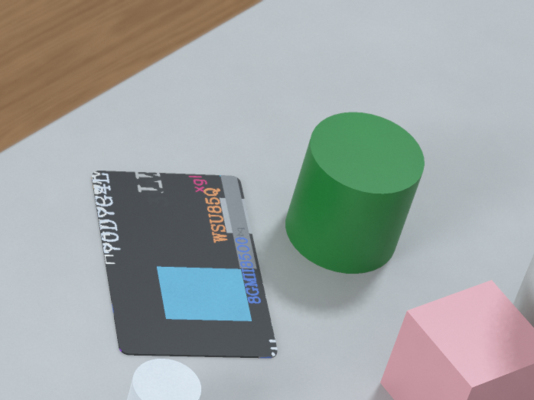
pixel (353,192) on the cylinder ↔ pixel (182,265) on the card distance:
0.064 m
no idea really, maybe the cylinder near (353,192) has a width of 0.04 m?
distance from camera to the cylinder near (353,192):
0.825 m
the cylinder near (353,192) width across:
0.039 m
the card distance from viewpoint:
0.84 m
